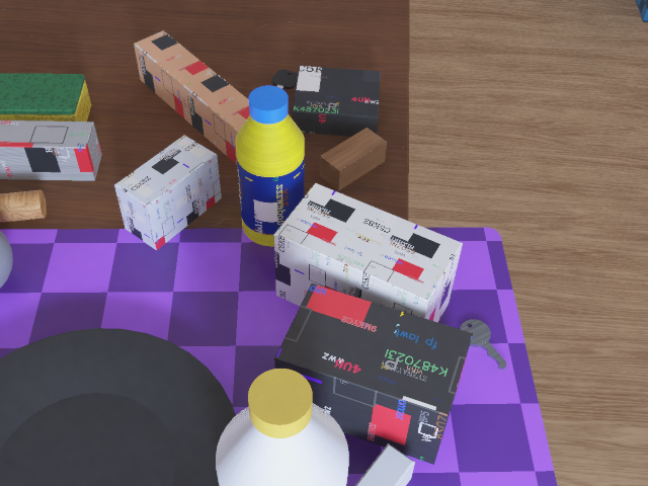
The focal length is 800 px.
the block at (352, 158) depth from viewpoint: 737 mm.
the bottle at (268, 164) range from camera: 624 mm.
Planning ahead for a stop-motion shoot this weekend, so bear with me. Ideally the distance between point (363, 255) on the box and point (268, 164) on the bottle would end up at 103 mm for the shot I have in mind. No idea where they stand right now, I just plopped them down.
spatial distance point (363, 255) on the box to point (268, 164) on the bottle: 106 mm.
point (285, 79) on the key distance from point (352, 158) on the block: 161 mm.
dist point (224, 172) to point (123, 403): 255 mm.
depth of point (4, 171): 737 mm.
